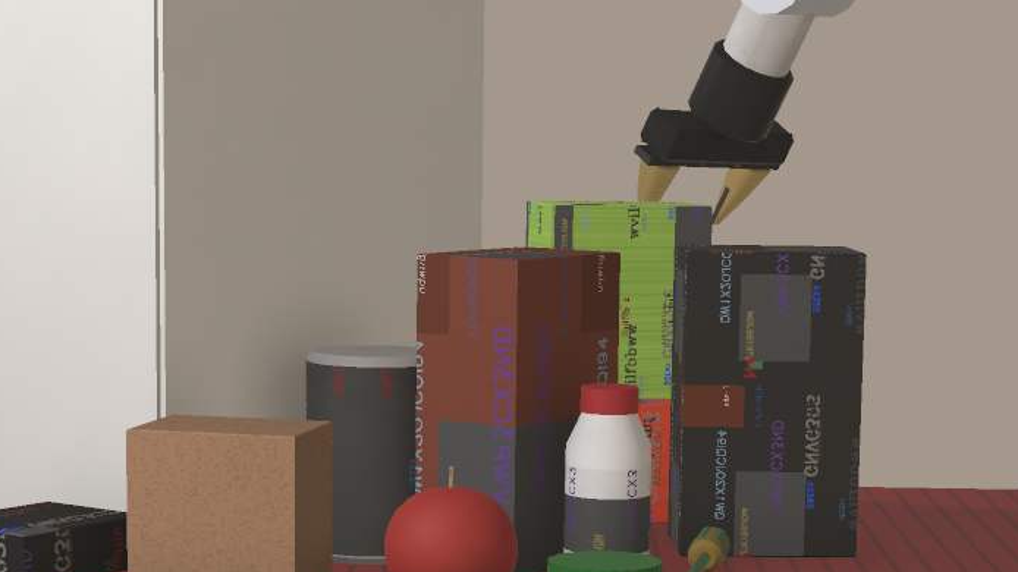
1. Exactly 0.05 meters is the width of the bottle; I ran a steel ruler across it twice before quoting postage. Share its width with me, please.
0.05 meters
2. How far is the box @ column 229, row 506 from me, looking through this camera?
1.5 meters
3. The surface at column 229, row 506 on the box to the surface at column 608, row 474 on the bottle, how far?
0.22 meters
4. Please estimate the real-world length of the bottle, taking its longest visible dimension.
0.1 meters
